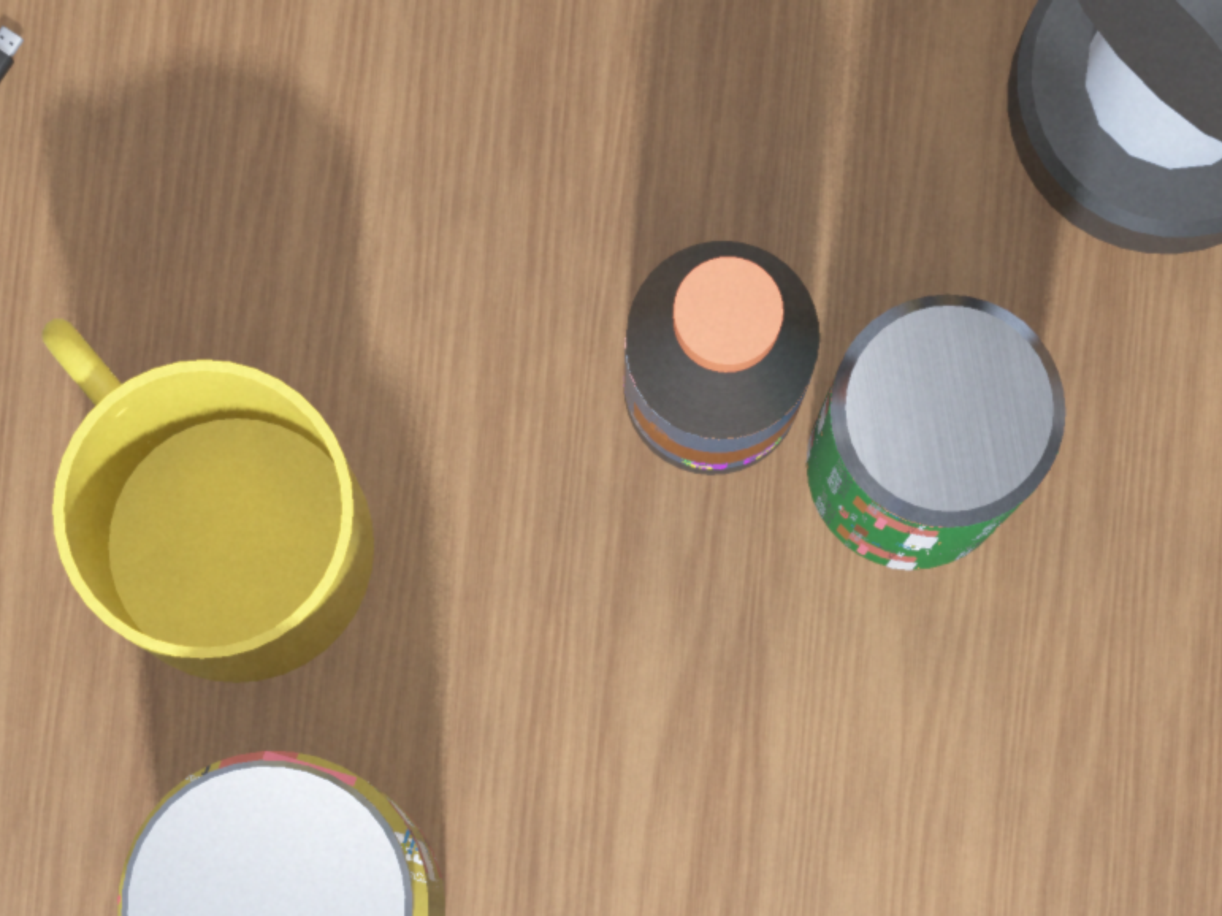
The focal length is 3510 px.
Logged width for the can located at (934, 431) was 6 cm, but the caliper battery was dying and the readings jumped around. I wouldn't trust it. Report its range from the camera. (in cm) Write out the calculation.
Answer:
True span ~ 6.5 cm
Edge pixels: (847, 350), (1014, 511)
Span in the image = sqrt((1014 - 847)**2 + (511 - 350)**2) = 232 px
Depth = focal length * true span / span in the image = 3510 * 6.5 / 232 = 98.3 cm
